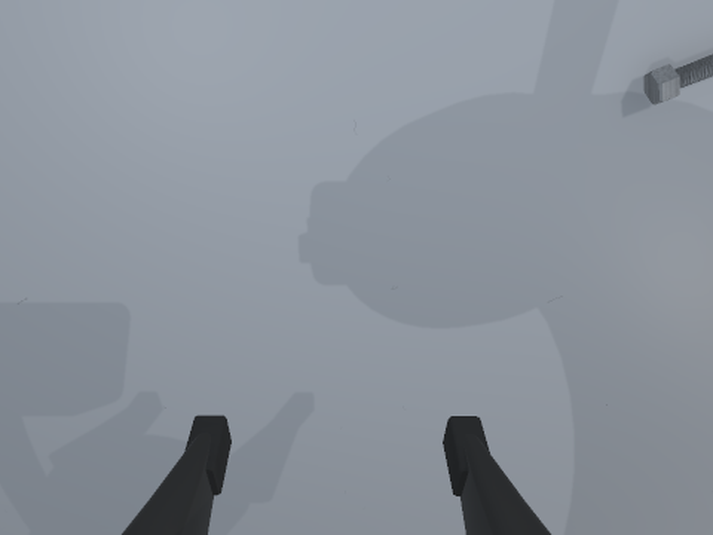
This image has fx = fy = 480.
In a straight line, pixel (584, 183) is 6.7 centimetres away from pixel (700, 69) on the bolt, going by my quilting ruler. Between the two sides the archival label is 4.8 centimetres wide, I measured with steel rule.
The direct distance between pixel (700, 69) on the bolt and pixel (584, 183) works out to 6.7 centimetres.
